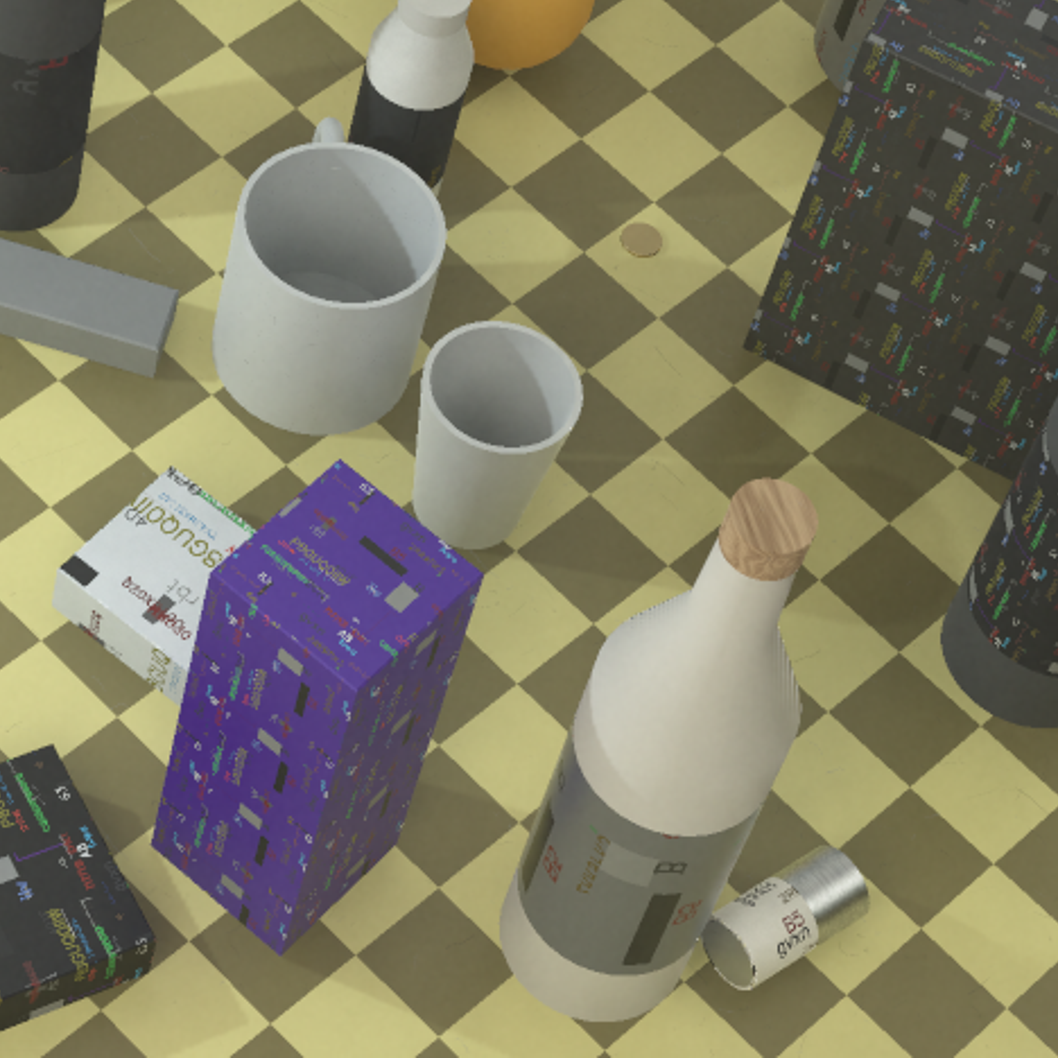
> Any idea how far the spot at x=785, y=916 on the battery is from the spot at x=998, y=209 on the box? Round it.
approx. 1 ft
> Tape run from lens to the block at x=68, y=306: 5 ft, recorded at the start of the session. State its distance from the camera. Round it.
5 ft
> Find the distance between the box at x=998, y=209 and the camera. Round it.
approx. 5 ft
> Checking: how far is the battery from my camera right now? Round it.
approx. 5 ft
